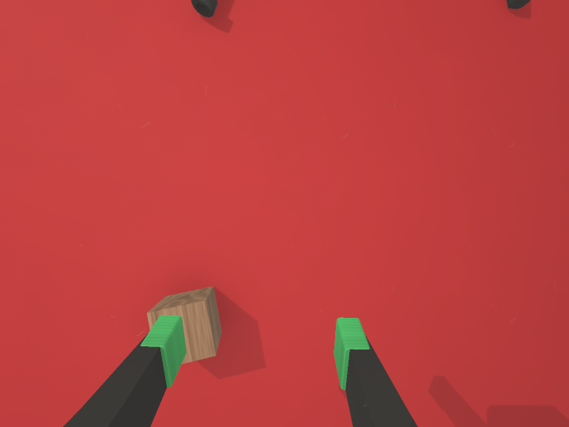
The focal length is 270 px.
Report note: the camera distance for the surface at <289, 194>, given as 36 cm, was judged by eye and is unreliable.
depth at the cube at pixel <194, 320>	18.2 cm.
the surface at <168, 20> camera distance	22.2 cm.
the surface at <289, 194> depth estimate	23.2 cm.
